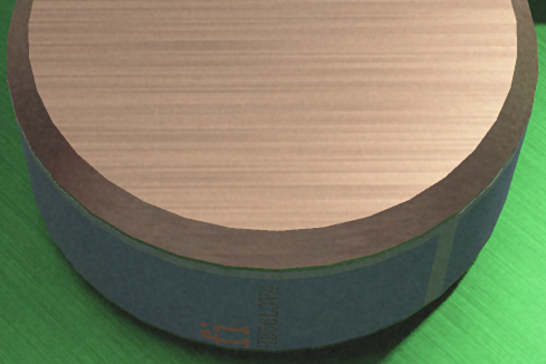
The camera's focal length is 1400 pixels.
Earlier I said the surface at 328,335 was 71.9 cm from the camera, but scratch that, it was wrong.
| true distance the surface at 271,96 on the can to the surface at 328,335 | 3.9 cm |
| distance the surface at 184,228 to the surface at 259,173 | 1.4 cm |
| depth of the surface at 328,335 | 22.1 cm |
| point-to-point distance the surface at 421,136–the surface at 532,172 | 4.6 cm |
